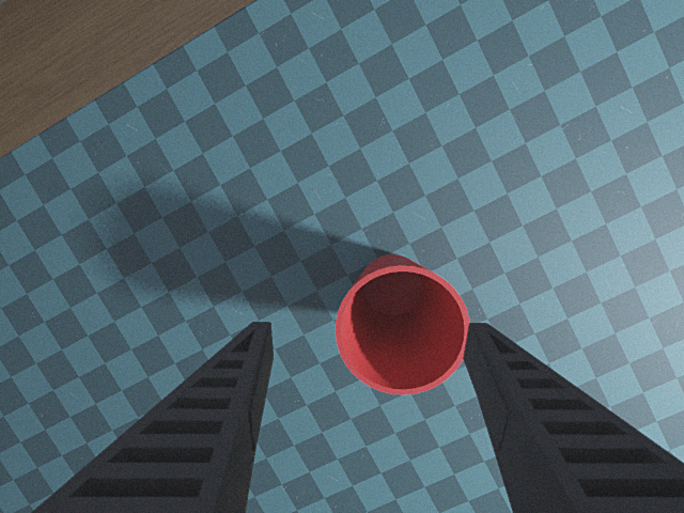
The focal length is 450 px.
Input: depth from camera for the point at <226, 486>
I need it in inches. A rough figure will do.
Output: around 3 inches
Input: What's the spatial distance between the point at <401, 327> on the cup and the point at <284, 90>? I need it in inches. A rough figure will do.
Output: around 8 inches
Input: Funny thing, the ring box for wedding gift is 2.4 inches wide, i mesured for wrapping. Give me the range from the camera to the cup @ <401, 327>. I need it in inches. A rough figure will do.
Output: around 13 inches
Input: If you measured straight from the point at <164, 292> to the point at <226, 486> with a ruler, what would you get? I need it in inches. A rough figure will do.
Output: around 12 inches
